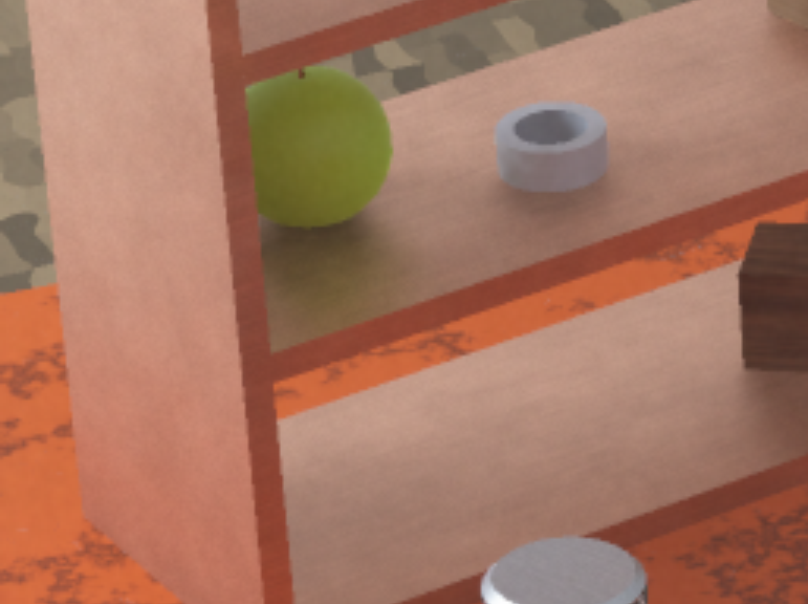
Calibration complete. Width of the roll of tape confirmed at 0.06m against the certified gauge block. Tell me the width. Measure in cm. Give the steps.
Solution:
True size ≈ 6.0 cm (as stated)
Answer: 6.0 cm
